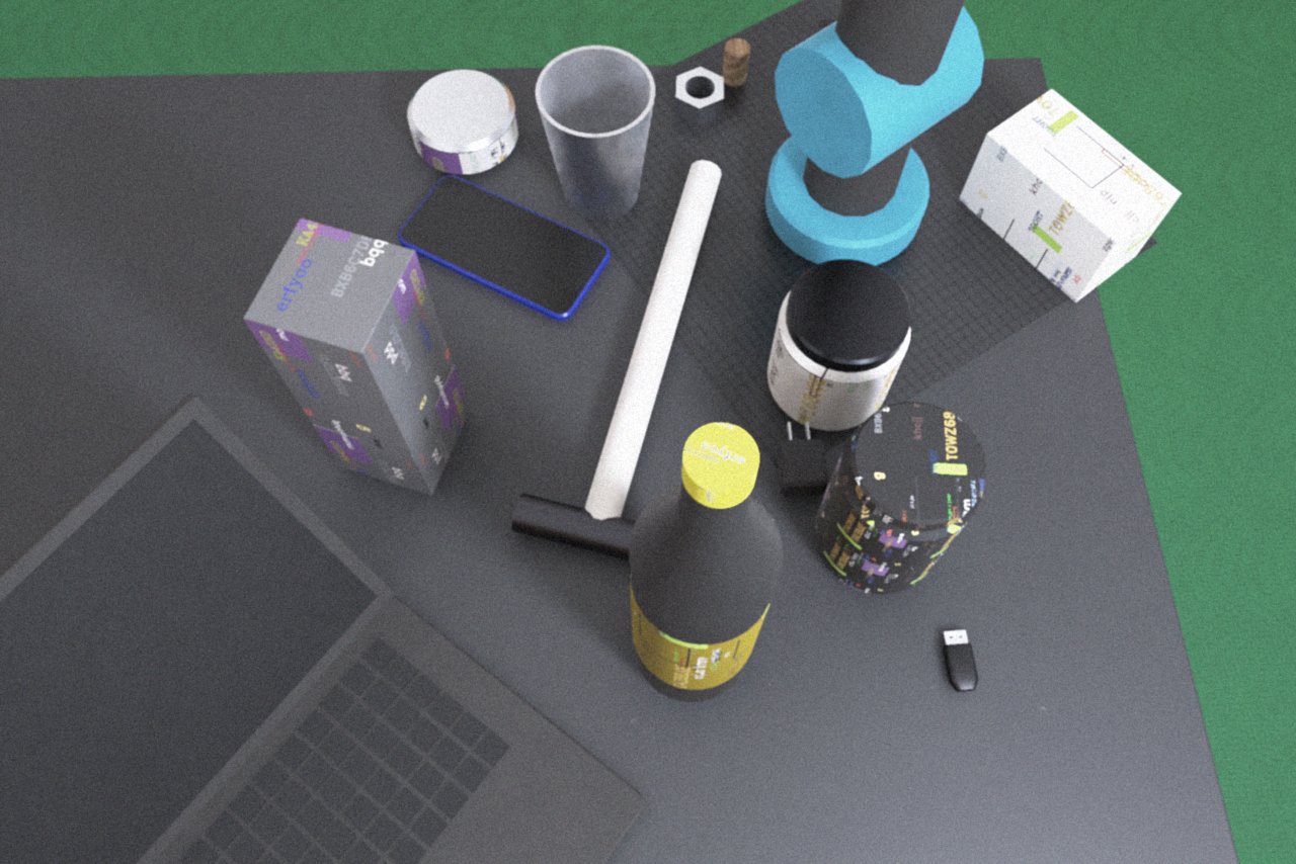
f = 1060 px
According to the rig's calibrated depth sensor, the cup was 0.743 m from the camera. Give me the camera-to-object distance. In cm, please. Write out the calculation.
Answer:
Distance from the camera ≈ 74.3 cm, as given
Answer: 74.3 cm
